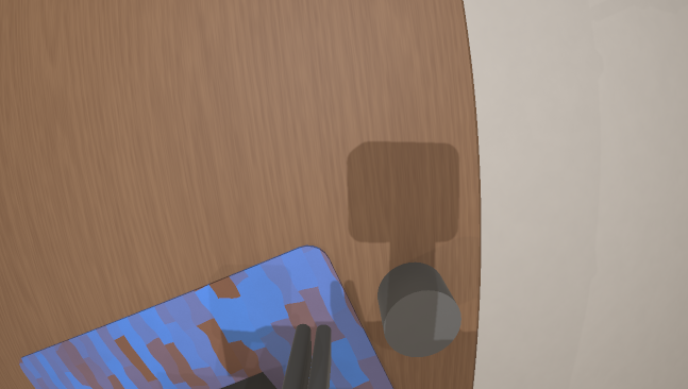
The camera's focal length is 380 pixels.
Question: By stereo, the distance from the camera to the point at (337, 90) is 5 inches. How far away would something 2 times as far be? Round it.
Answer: 10 inches

